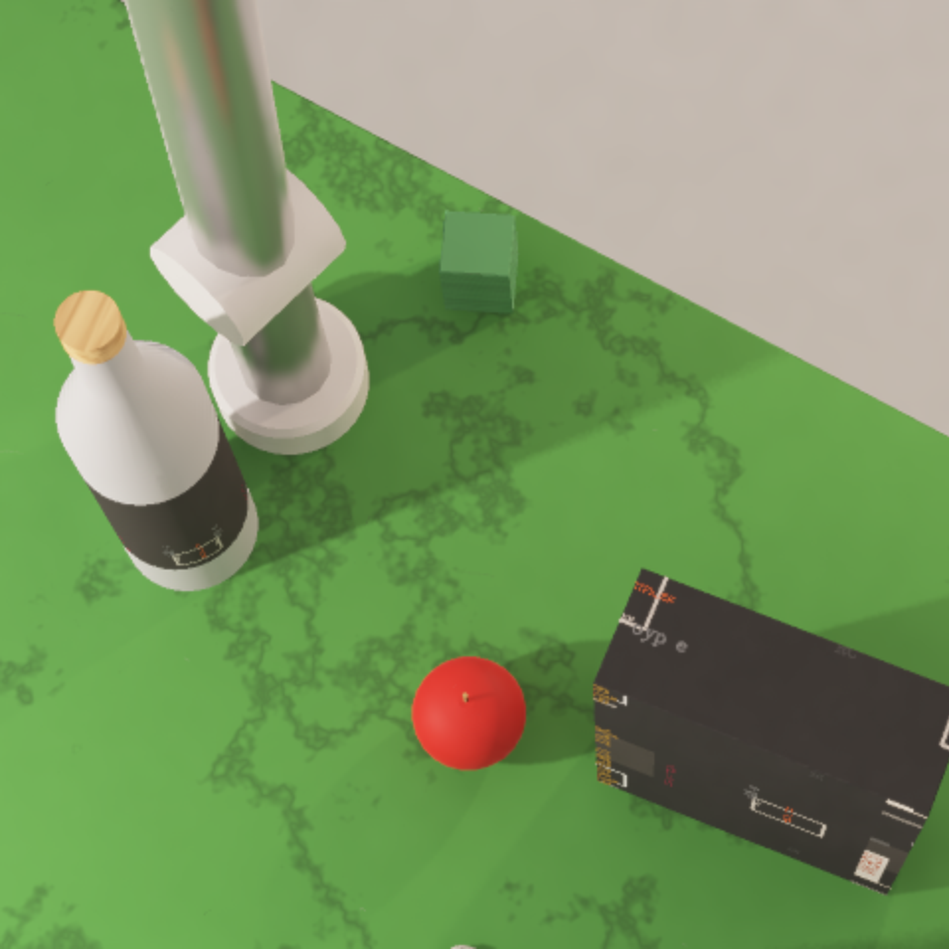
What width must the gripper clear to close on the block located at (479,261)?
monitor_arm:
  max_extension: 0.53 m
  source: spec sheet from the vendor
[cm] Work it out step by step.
Distance ≈ 146.2 cm
Edge pixels: (442, 260), (517, 264)
Size in the image = √((517 - 442)² + (264 - 260)²) = 75 px
Focal length ≈ 2580 px
True size = distance · size in the image / focal length = 146.2 · 75 / 2580 = 4.2 cm
